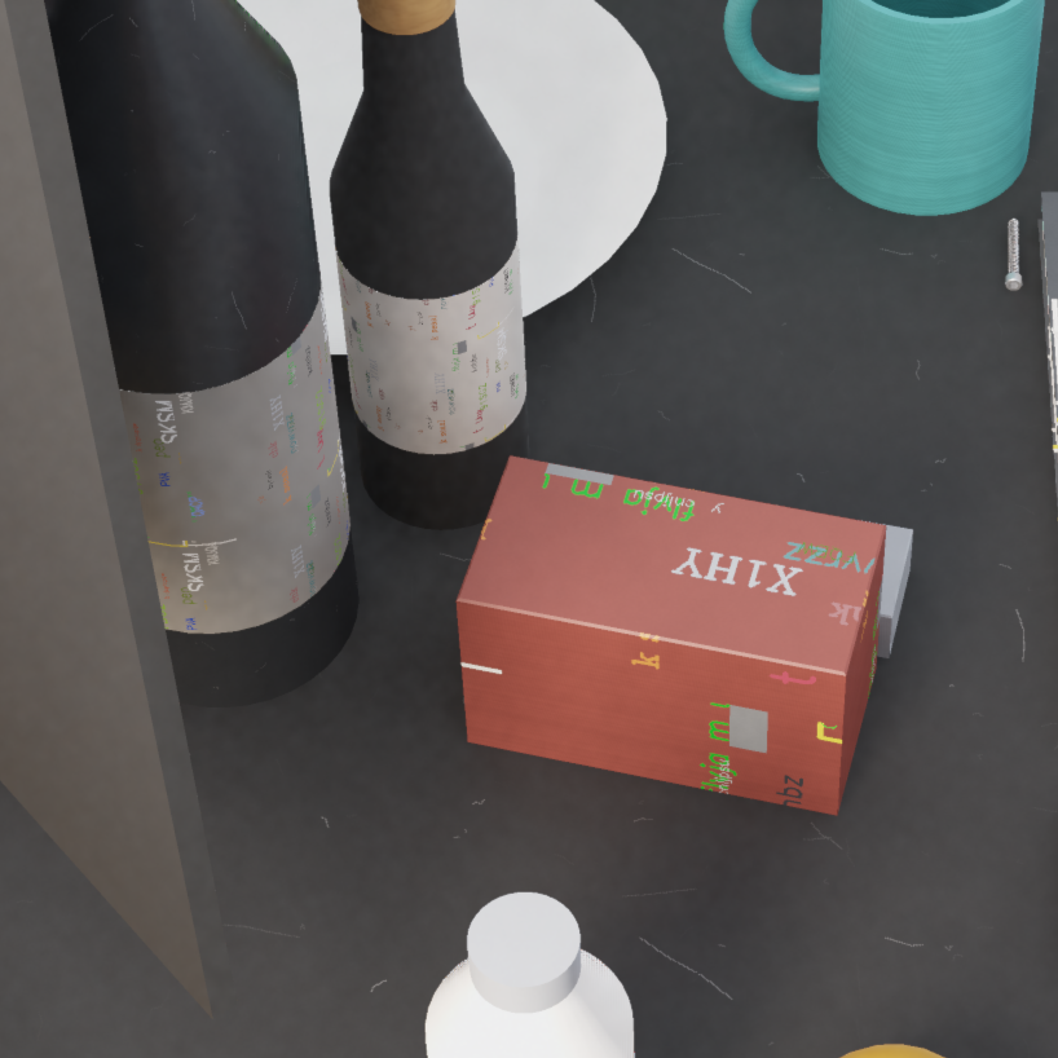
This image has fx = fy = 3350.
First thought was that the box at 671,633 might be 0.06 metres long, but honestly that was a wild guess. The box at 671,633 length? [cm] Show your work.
Depth: about 107.0 cm
Endpoints: (459, 591), (873, 672)
Apparent size = sqrt((873 - 459)^2 + (672 - 591)^2) = 422 px
Physical size = depth * apparent size / focal length = 107.0 * 422 / 3350 = 13.5 cm
